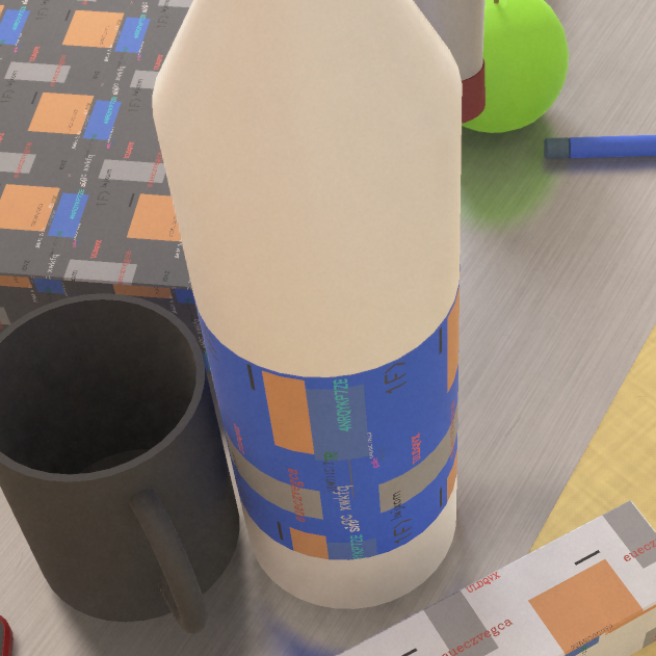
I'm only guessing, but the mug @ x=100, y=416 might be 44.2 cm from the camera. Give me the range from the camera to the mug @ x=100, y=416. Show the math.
Actual span ≈ 13.1 cm
Edge pixels: (65, 298), (139, 620)
Apparent span = √((139 - 65)² + (620 - 298)²) = 330 px
Focal length ≈ 1370 px
Depth = focal length · actual span / apparent span = 1370 · 13.1 / 330 = 54.4 cm
